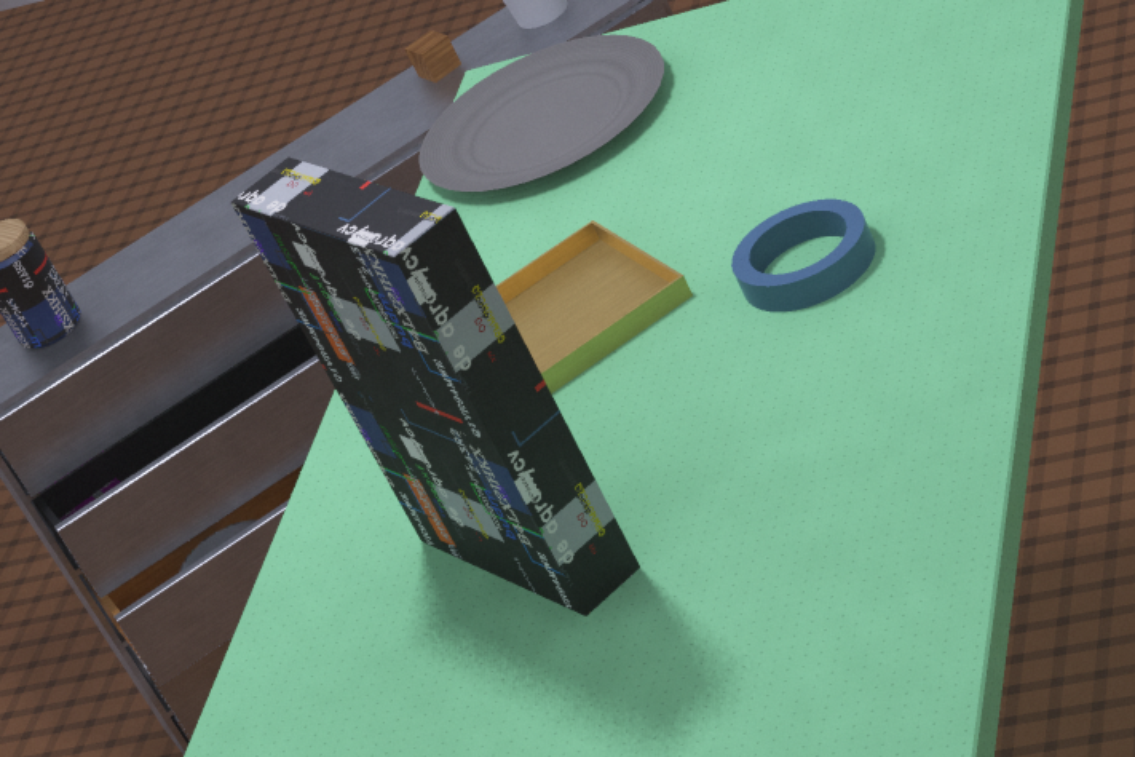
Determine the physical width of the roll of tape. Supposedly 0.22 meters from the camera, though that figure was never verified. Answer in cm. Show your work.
Depth: about 219.5 cm
Endpoints: (741, 286), (866, 224)
Size in pixels = sqrt((866 - 741)^2 + (286 - 224)^2) = 140 px
Focal length: about 3040 px
True size = depth * size in pixels / focal length = 219.5 * 140 / 3040 = 10.1 cm
